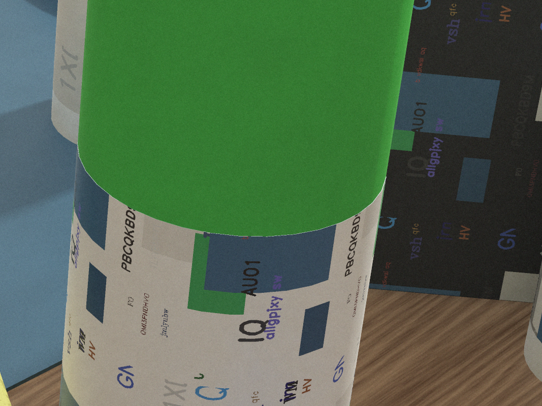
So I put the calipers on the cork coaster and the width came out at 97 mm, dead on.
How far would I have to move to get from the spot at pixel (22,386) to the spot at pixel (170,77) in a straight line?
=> 240 mm
